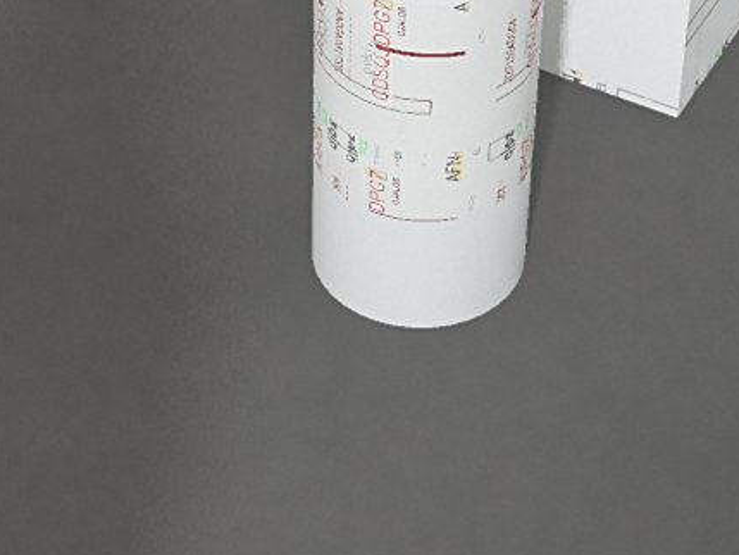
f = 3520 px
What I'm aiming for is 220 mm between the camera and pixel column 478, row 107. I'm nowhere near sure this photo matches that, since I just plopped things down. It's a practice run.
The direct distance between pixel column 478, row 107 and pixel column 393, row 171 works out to 30 mm.
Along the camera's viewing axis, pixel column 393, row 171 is 934 mm out.
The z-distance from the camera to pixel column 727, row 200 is 1012 mm.
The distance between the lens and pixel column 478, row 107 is 921 mm.
